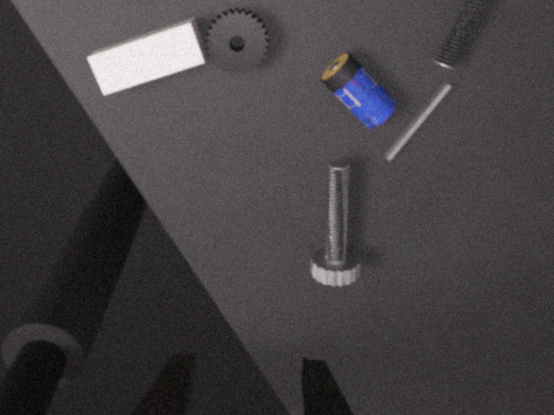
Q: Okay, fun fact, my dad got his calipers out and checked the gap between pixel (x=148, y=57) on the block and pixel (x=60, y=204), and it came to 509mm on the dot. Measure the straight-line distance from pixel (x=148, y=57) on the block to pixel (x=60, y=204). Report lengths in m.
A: 0.509 m
